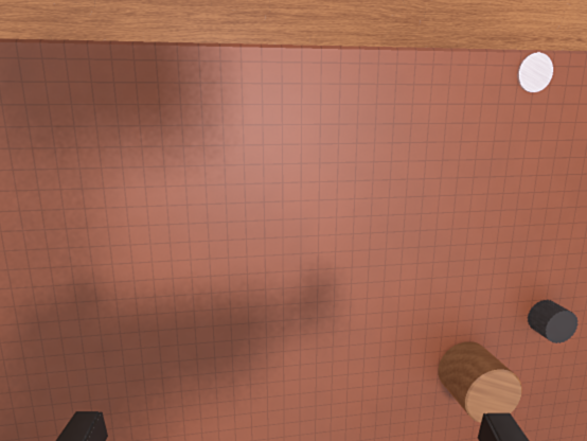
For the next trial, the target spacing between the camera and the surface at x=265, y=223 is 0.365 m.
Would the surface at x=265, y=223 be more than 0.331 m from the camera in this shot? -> No
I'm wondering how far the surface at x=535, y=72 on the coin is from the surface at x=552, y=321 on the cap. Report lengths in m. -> 0.164
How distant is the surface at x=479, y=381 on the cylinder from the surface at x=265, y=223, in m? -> 0.167
